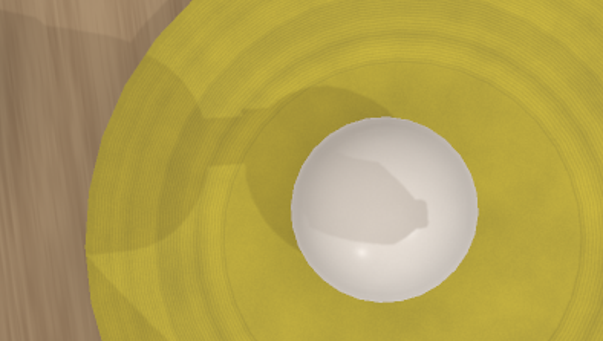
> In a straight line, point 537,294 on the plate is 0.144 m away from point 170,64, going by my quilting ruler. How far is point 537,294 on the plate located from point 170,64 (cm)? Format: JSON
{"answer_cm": 14.4}
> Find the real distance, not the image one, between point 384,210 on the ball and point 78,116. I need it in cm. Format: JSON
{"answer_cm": 11.8}
